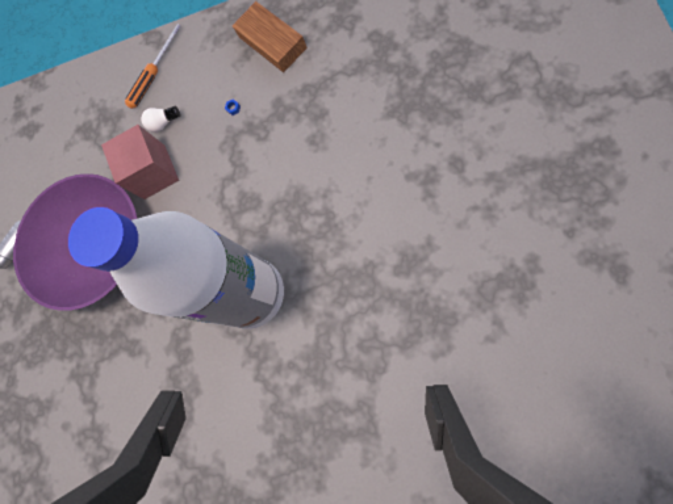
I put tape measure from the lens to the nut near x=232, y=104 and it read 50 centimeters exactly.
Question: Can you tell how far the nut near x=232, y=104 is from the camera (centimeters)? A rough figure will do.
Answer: 50 centimeters

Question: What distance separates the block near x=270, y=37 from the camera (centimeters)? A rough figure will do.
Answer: 49 centimeters

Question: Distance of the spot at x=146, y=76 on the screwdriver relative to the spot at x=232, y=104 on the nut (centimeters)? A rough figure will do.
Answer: 10 centimeters

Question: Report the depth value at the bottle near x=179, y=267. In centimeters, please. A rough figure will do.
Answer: 29 centimeters

